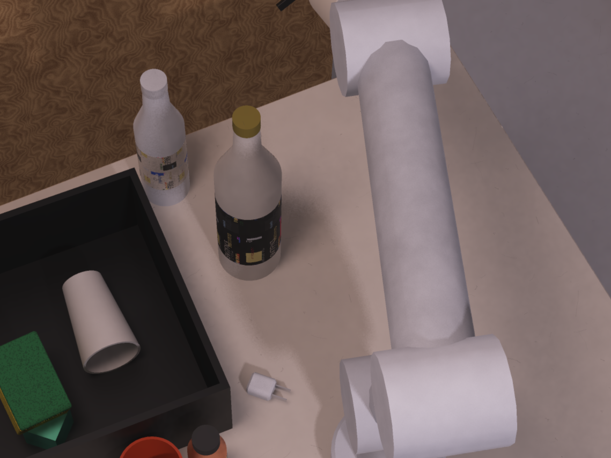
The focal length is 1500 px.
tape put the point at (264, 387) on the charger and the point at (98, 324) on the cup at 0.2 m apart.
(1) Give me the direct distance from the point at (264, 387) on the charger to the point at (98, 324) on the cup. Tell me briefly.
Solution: I get 0.2 m.
